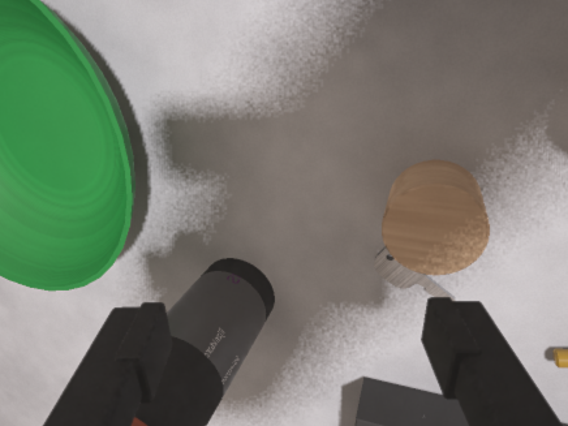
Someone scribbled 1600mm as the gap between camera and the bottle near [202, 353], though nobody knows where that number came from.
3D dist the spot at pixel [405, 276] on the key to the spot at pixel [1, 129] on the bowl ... 256mm.
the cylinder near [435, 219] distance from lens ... 159mm.
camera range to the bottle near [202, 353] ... 179mm.
